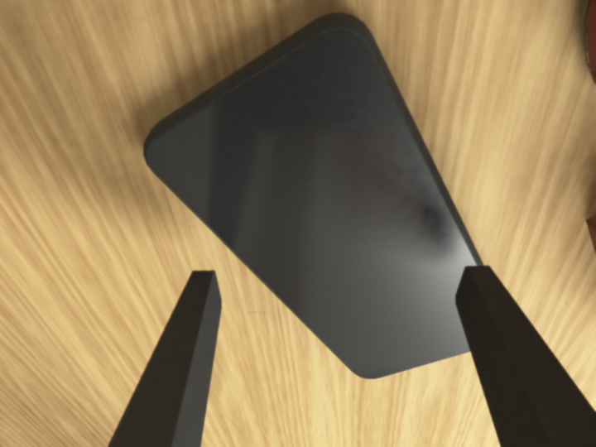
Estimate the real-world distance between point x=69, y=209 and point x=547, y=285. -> Around 0.174 meters.
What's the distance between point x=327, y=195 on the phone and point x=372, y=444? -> Somewhere around 0.195 meters.
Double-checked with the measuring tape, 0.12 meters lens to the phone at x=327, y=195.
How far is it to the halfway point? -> Going by the figure you gave, it's 0.06 meters.
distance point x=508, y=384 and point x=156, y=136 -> It comes to 0.105 meters.
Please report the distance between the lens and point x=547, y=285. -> 0.155 meters.
